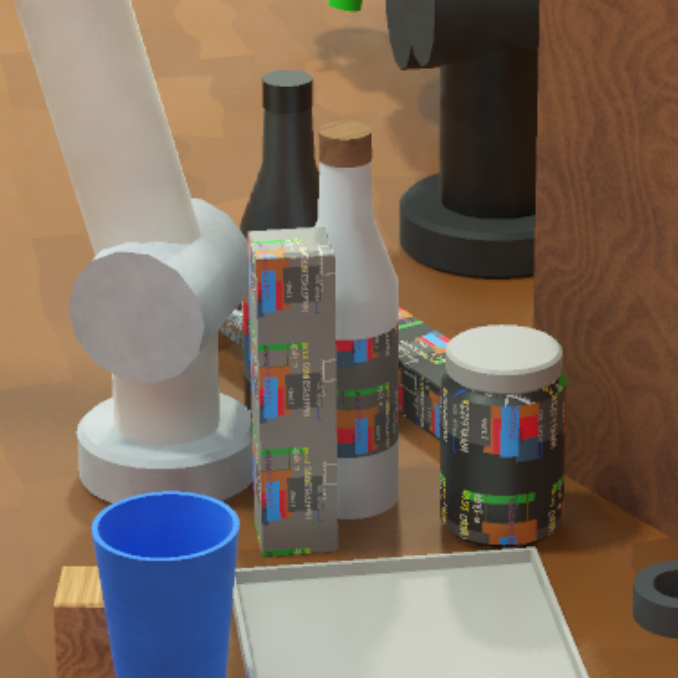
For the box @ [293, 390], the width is 0.05 metres.
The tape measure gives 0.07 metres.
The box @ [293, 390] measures 0.07 metres across.
